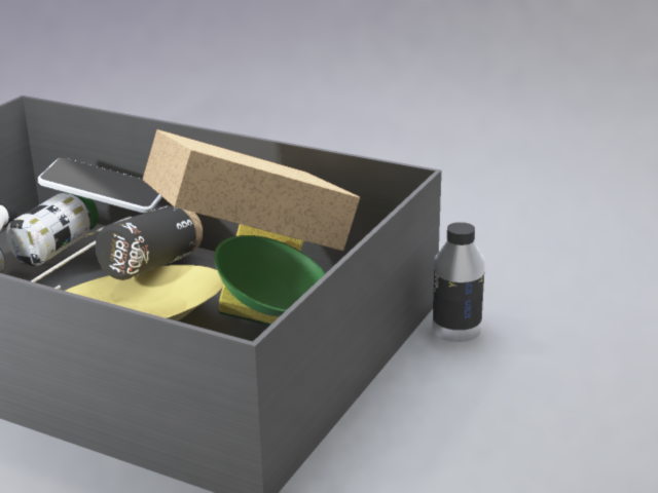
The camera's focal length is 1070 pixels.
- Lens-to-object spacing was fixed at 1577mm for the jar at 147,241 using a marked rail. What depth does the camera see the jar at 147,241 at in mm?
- That's 1577mm.
